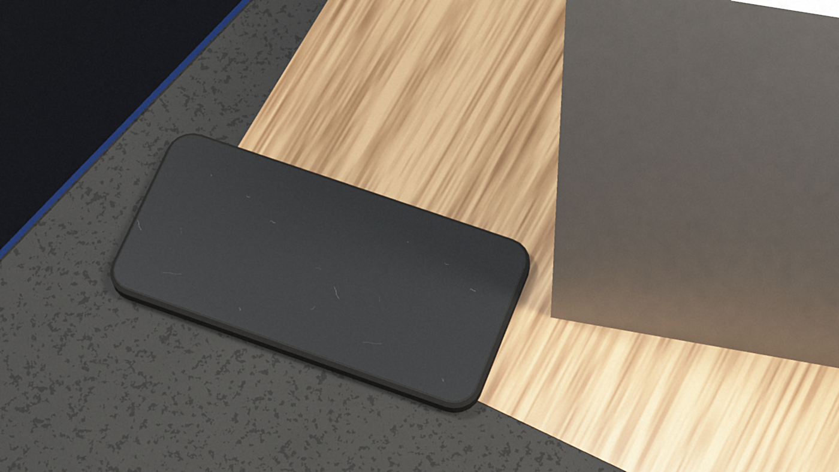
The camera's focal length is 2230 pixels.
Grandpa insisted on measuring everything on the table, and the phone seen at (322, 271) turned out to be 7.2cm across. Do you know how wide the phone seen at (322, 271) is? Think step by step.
Real size = 7.2 cm (given)
There's nothing to calculate: the width is 7.2 cm.
